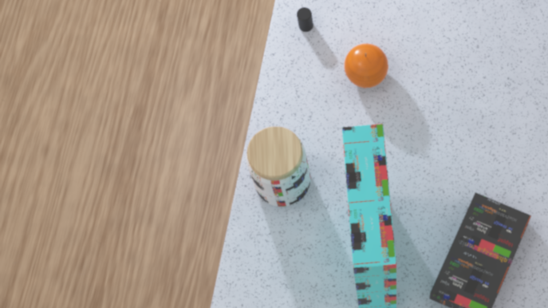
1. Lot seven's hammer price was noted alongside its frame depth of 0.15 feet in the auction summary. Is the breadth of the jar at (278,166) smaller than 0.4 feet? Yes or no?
Yes.
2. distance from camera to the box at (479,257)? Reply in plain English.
Roughly 5.3 feet from the viewpoint.
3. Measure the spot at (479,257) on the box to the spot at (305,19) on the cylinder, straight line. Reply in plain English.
Around 1.5 feet, point to point.
